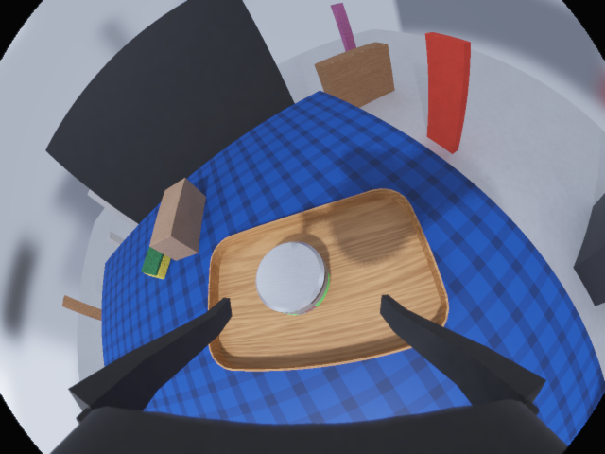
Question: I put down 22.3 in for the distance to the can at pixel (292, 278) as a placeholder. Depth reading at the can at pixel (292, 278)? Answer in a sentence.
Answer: Measured from the camera, the can at pixel (292, 278) is 9 in away.

